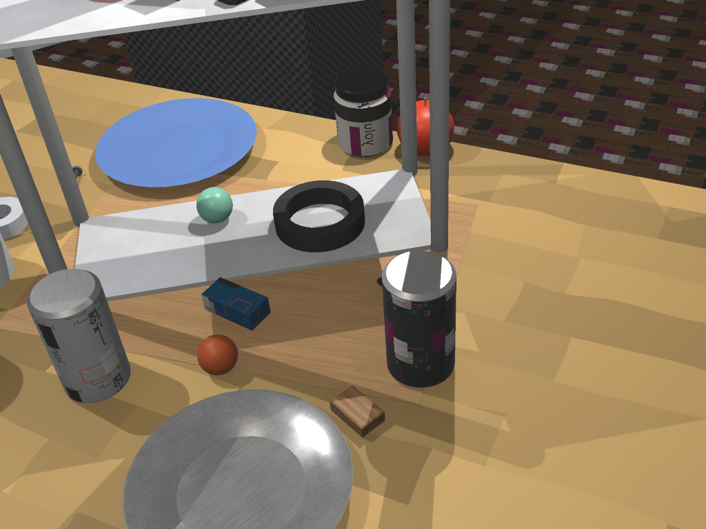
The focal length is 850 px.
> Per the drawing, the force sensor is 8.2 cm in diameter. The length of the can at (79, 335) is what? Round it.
13 cm
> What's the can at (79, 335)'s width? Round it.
6 cm
